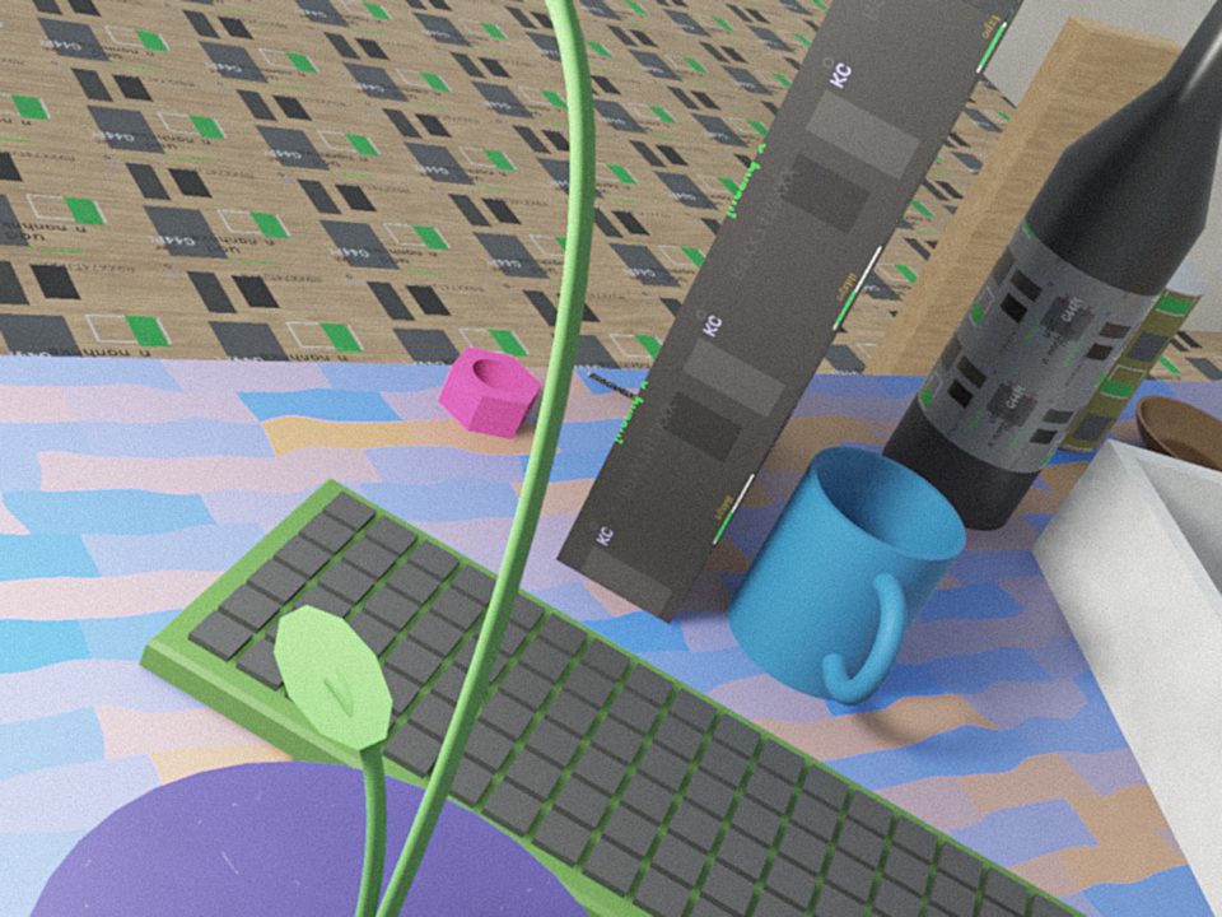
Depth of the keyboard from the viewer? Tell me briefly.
About 586 millimetres from the camera.
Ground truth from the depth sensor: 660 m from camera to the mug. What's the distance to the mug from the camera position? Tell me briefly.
About 660 millimetres, going by the photo. Is 660 m a typo?
